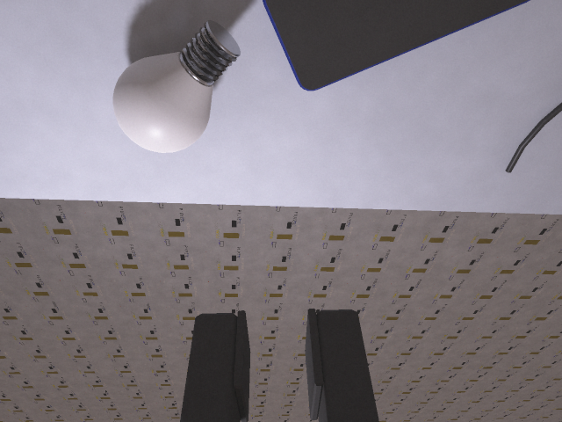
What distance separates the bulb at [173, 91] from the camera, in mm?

I'd estimate 221 mm.

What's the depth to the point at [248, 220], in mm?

Maybe 1485 mm.

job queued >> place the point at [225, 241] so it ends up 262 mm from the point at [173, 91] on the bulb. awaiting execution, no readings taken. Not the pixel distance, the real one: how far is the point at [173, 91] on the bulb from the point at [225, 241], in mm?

About 1367 mm, straight-line.

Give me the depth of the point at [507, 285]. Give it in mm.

It's roughly 1898 mm from the lens.

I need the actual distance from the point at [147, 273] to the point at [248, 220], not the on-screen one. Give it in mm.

It's about 551 mm.

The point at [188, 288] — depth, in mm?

Its depth is about 1787 mm.

